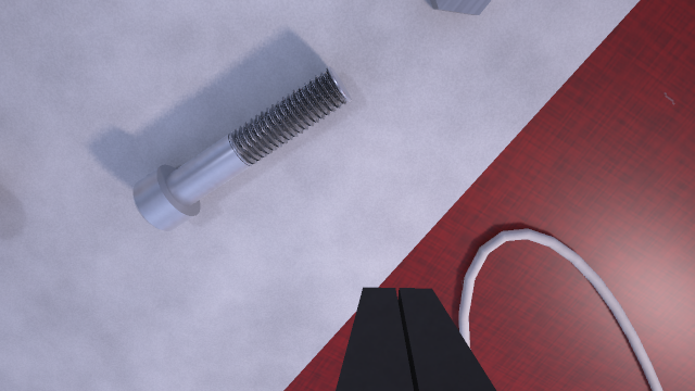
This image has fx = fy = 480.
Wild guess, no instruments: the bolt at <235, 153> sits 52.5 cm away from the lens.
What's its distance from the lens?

Roughly 18.5 cm from the viewpoint.

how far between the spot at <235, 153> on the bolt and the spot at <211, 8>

That's roughly 5.7 cm.

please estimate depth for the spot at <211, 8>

18.5 cm.

